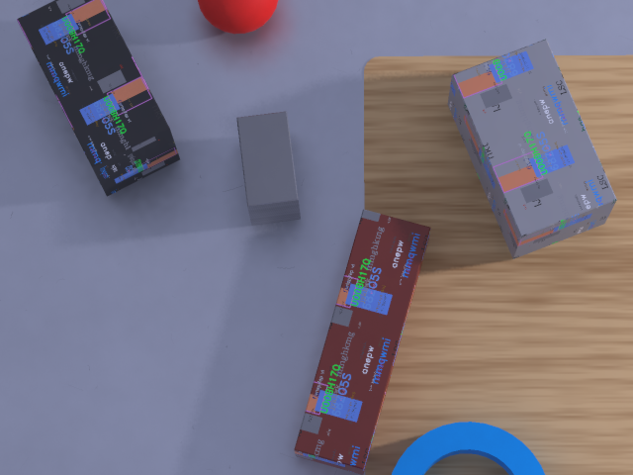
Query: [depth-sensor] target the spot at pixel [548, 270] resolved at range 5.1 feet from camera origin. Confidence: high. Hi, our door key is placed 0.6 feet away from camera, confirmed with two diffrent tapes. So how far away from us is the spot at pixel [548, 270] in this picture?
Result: 5.1 feet.
